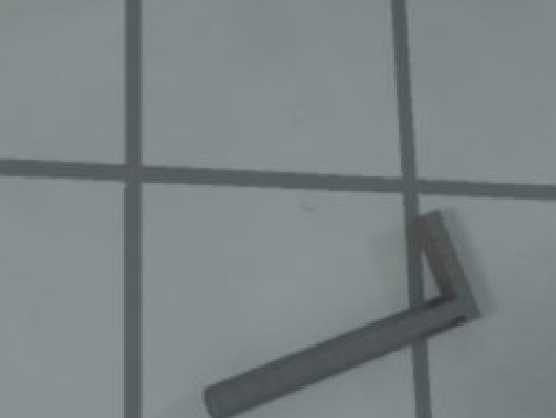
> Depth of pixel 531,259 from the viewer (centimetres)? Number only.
23.4
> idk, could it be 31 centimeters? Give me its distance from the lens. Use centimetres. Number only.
23.4
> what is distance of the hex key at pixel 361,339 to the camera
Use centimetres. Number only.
21.3
